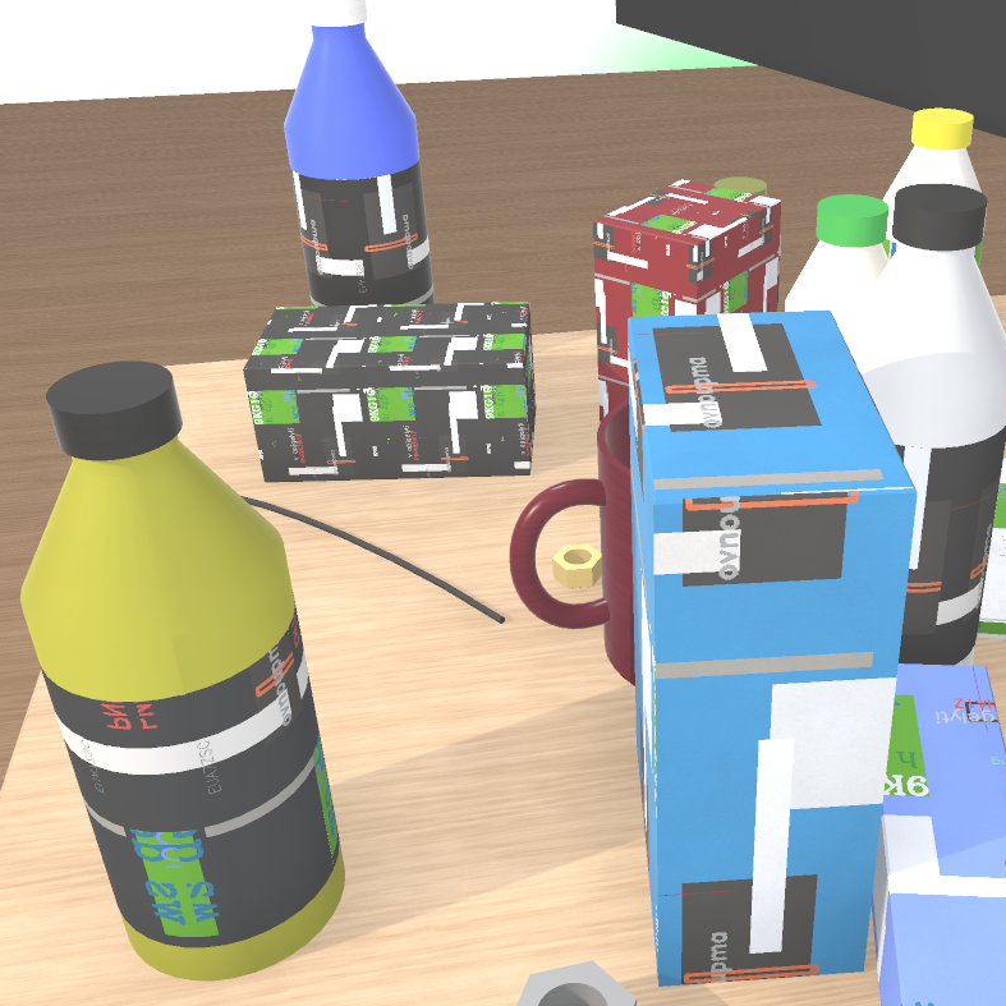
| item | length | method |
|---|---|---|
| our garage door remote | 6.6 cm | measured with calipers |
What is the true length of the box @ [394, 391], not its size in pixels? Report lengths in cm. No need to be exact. 14
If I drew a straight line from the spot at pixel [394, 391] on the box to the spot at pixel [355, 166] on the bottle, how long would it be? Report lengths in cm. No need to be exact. 12
